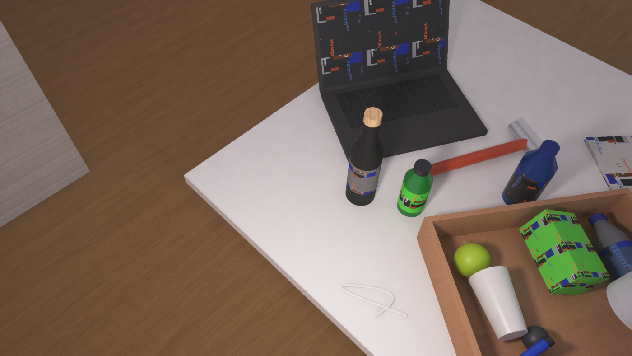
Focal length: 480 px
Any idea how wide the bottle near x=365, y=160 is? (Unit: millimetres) 56 mm
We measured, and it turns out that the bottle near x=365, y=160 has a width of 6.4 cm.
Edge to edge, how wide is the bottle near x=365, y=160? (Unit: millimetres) 64 mm
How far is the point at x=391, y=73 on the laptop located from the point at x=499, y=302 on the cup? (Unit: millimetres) 679 mm
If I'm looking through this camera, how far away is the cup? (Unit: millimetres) 878 mm
